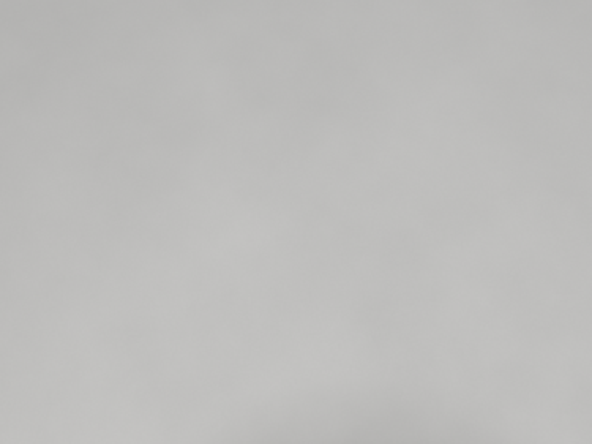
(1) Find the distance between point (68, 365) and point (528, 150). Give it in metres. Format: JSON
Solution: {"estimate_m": 0.174}
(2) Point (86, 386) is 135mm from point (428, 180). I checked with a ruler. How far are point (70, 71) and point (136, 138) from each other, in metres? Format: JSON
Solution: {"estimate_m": 0.037}
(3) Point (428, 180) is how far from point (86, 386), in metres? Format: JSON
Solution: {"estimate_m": 0.135}
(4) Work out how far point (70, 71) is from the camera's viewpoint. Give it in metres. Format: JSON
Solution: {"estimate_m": 0.258}
